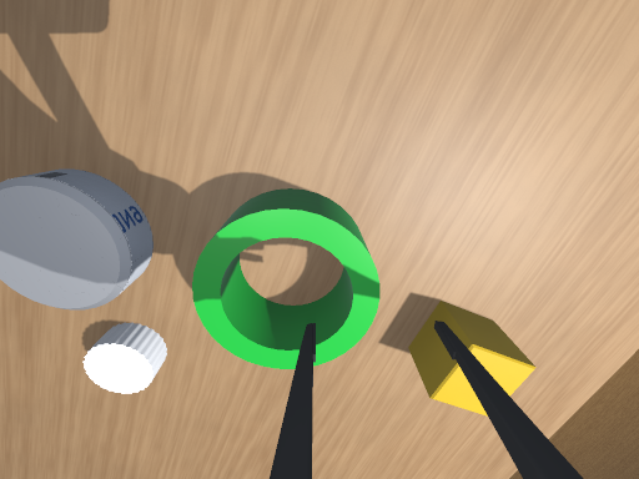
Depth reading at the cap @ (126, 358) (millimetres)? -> 213
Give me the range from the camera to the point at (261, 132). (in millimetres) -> 179
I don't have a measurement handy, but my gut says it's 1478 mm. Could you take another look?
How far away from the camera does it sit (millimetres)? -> 179
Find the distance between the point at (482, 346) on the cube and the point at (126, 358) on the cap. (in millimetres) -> 246
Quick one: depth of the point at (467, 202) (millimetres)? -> 199
